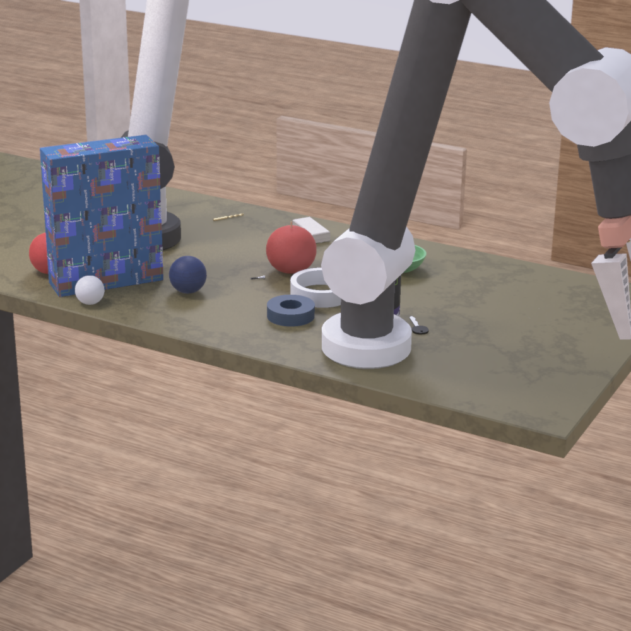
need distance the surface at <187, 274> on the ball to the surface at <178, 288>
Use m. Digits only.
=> 0.03
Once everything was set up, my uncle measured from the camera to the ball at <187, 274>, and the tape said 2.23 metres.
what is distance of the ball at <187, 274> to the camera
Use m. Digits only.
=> 2.23
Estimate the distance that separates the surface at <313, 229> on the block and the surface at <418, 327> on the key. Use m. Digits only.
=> 0.37
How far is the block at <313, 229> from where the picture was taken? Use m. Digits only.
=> 2.46
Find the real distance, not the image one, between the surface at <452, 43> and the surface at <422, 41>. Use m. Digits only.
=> 0.04
